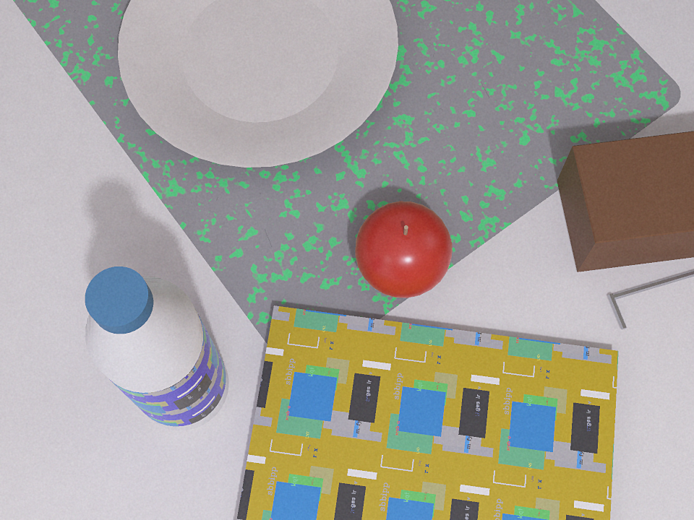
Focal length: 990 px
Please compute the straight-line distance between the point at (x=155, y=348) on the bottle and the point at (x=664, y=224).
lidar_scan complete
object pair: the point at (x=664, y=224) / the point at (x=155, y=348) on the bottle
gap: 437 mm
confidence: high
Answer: 437 mm.
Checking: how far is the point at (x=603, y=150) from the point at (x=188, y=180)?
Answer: Approximately 379 mm.
